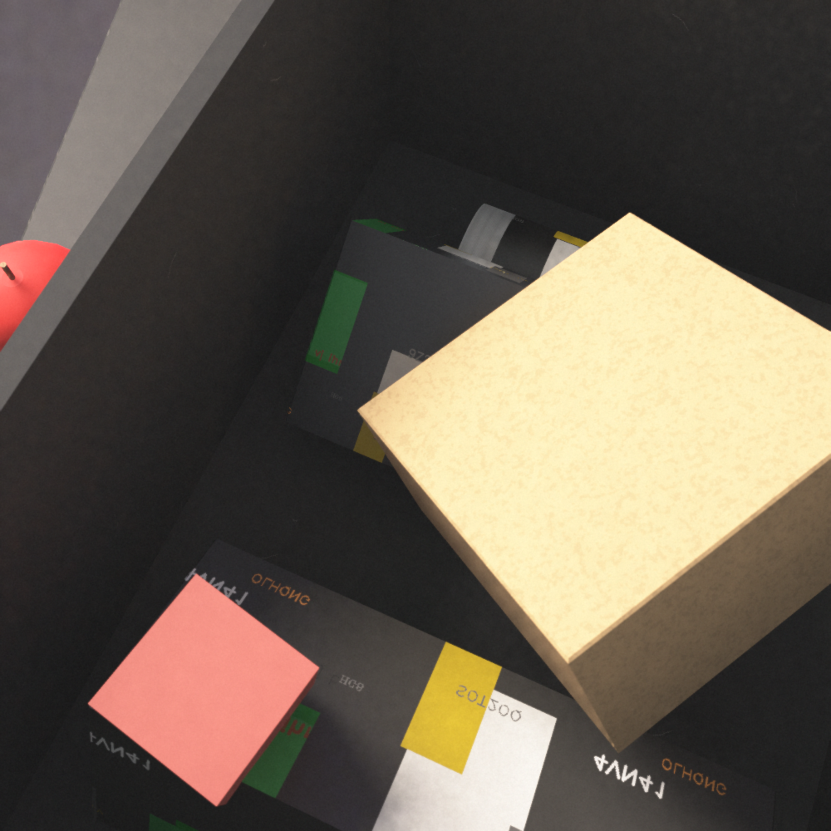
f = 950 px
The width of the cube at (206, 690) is 4.4 centimeters.
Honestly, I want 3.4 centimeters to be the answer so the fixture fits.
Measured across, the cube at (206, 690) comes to 4.4 centimeters.
